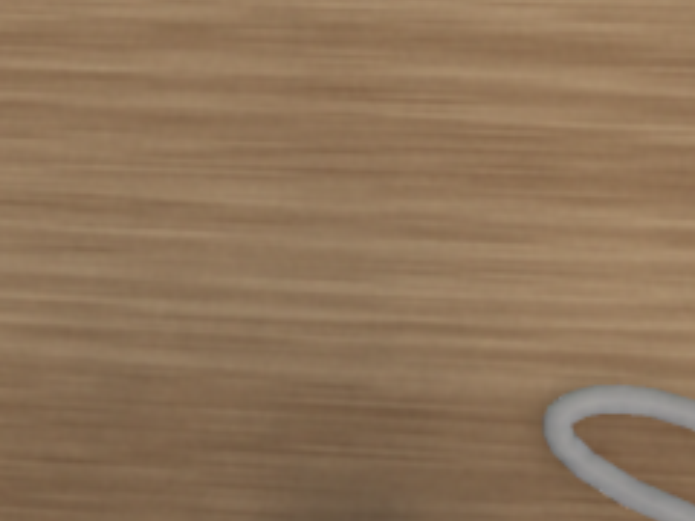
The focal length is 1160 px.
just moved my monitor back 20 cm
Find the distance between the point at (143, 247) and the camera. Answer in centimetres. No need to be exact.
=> Along the camera's viewing axis, the point at (143, 247) is 25 cm out.
